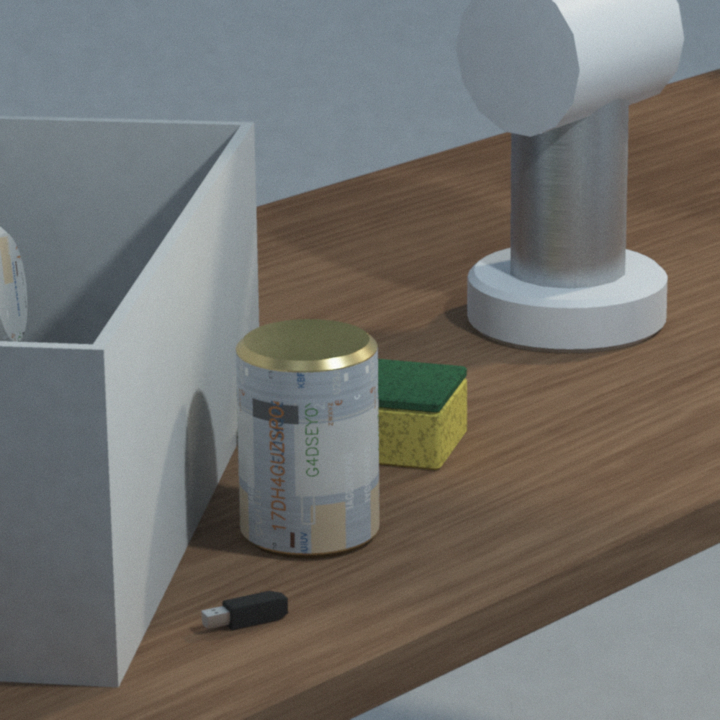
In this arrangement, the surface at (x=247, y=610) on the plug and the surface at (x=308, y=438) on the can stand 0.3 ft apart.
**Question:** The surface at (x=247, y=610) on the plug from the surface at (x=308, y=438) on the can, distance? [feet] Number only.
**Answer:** 0.3

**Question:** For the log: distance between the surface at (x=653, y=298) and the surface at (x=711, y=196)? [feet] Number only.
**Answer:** 0.9

